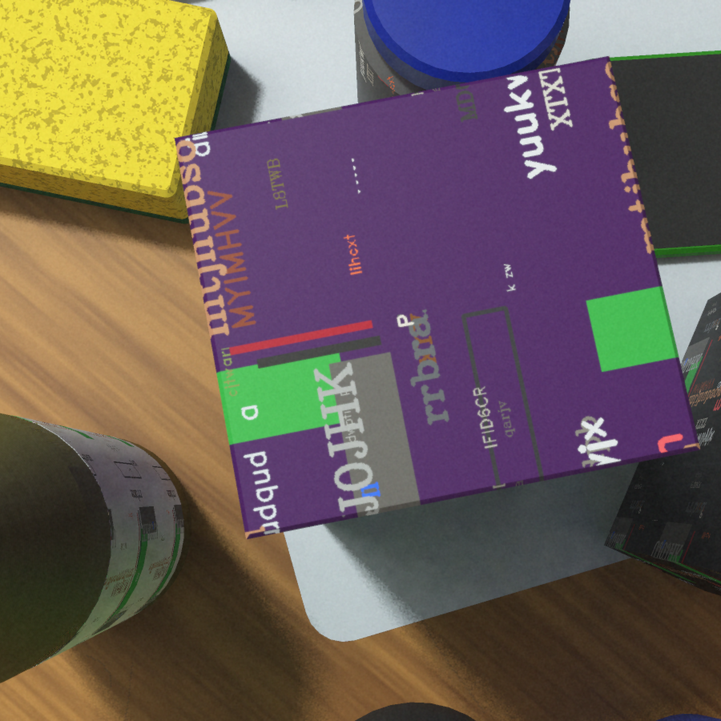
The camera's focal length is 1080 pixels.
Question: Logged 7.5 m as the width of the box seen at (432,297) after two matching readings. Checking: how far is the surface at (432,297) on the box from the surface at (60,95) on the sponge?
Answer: 22.1 centimeters

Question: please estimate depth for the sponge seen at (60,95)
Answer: 35.4 centimeters

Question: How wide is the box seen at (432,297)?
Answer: That 7.5 m doesn't fit this picture. I'd estimate 7.5 centimeters.

